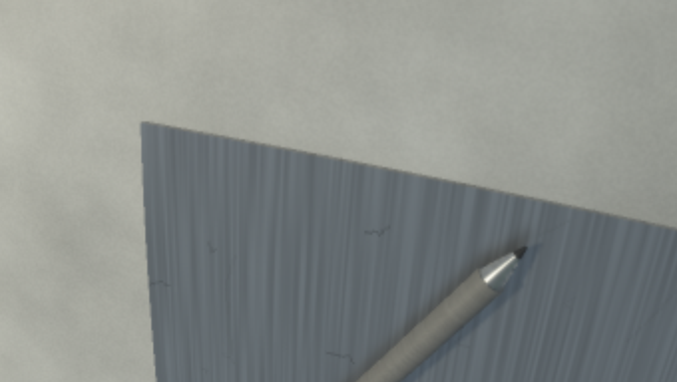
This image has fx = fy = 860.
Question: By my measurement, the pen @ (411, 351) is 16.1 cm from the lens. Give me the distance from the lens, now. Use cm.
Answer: Depth: 16.1 cm.

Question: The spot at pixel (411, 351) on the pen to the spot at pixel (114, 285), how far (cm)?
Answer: I get 7.1 cm.

